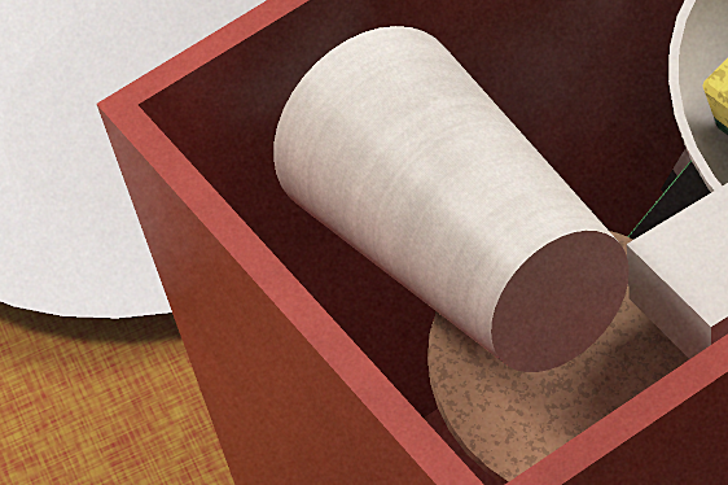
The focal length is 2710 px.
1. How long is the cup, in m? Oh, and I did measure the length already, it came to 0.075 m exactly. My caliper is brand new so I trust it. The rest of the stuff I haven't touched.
0.075 m
